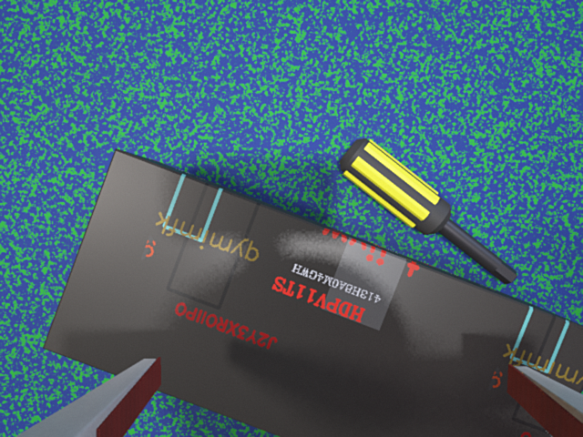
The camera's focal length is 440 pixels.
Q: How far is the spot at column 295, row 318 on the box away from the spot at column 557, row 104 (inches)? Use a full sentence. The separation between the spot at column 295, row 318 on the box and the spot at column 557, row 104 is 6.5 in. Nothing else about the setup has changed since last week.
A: The 3D distance between the spot at column 295, row 318 on the box and the spot at column 557, row 104 comes to 6.5 in.
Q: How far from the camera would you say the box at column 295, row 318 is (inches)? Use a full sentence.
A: The camera sees the box at column 295, row 318 at a depth of 6.4 in.
